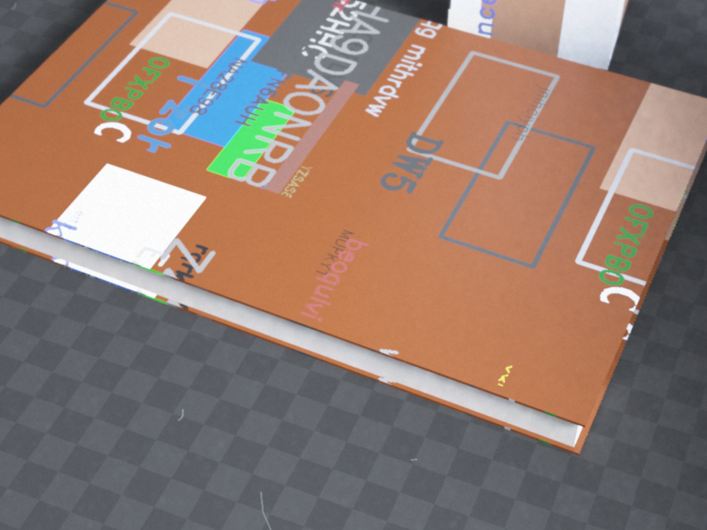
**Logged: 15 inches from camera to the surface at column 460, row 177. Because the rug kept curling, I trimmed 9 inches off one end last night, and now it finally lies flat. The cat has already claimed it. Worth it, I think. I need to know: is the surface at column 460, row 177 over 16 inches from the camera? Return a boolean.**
False

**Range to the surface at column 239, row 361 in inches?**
14 inches

